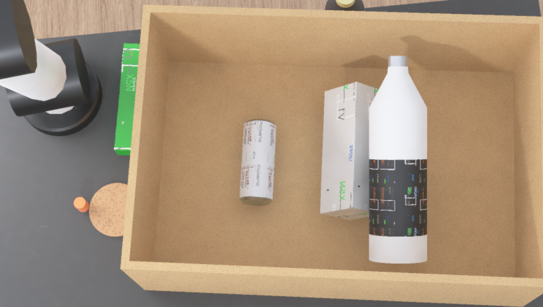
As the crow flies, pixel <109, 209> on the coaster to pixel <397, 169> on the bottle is 48 centimeters.
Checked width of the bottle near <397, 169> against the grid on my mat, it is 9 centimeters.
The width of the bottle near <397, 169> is 9 centimeters.
